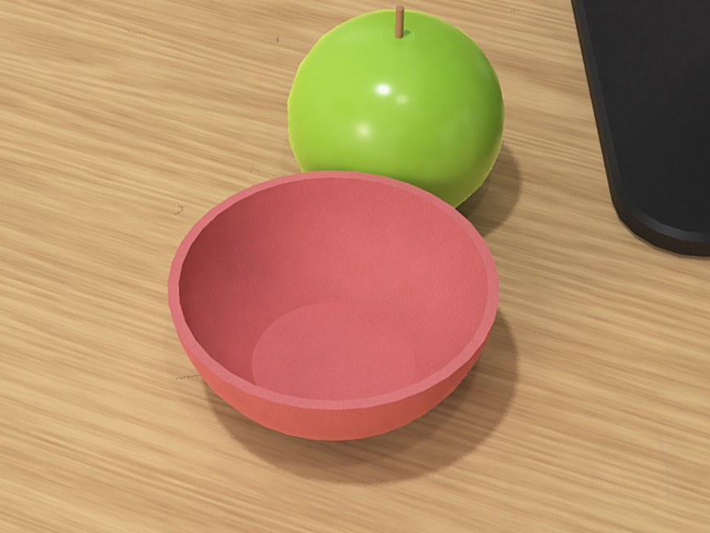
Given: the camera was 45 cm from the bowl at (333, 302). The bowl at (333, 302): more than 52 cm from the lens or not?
No
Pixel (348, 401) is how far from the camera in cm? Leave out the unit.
38
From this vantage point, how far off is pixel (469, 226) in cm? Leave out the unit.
43
